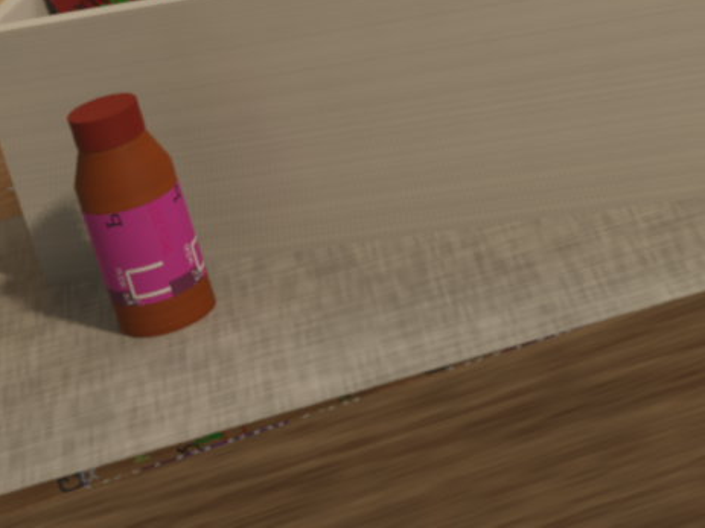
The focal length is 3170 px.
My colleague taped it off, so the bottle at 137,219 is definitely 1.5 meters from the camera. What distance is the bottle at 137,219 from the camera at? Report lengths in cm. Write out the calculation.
Depth ≈ 150.0 cm, as given
So the depth is 150.0 cm.
